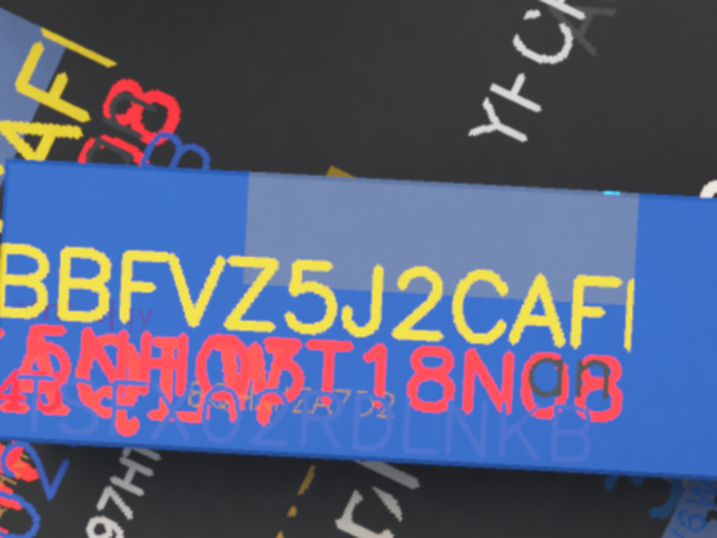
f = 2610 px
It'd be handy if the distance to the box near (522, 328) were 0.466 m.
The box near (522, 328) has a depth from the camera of 0.436 m.
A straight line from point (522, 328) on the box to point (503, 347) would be 0.005 m long.
